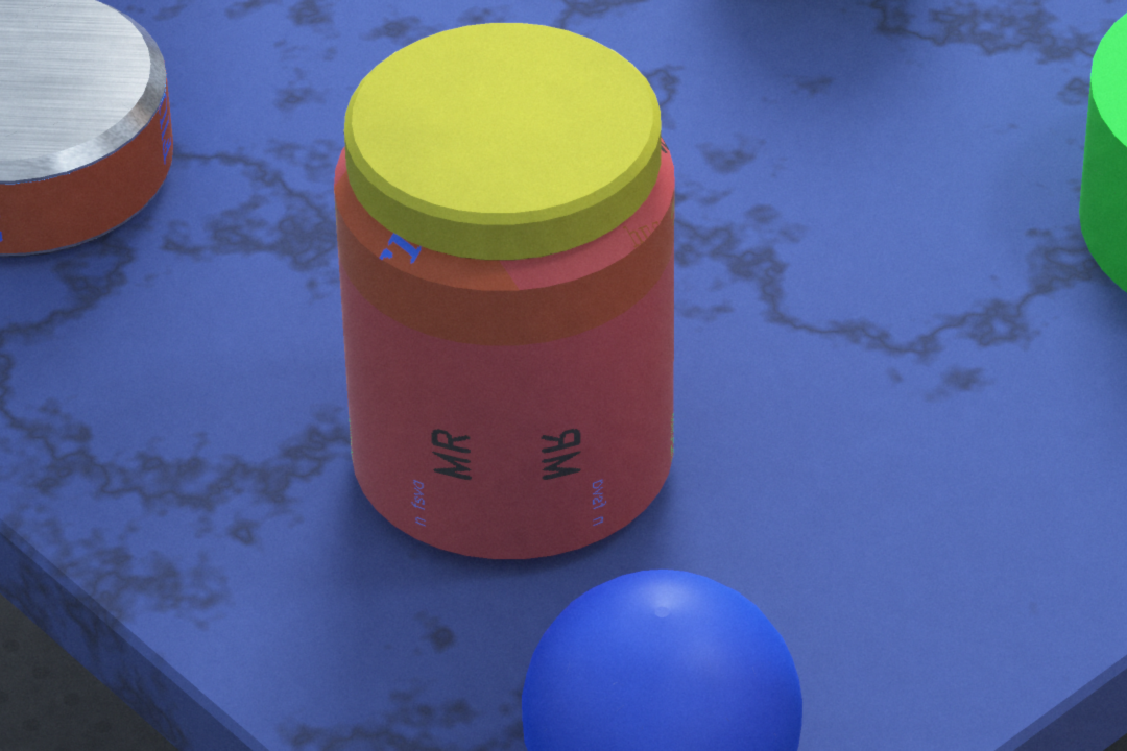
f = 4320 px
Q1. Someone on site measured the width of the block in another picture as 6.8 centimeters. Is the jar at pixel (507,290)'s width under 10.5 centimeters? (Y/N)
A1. Y.

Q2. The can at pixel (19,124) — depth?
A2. 119 centimeters.

